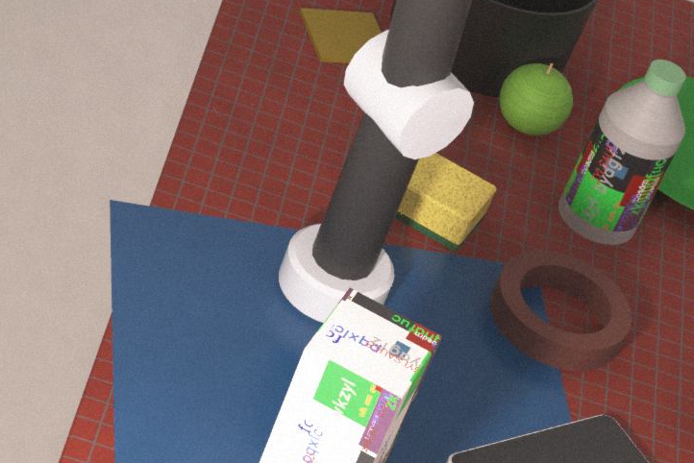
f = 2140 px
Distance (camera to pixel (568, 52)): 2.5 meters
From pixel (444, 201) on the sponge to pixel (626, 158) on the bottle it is 0.2 meters.
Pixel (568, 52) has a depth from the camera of 2.5 meters.
